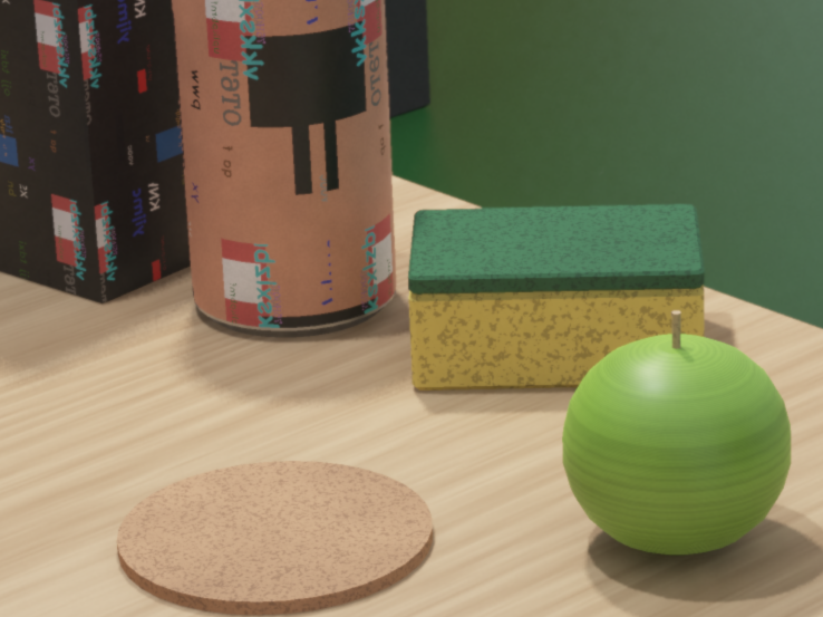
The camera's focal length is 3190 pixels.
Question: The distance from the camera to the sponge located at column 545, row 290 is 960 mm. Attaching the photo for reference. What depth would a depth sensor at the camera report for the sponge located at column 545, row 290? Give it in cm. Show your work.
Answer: Depth ≈ 96.0 cm (given)
No estimate is needed, so the answer is 96.0 cm.
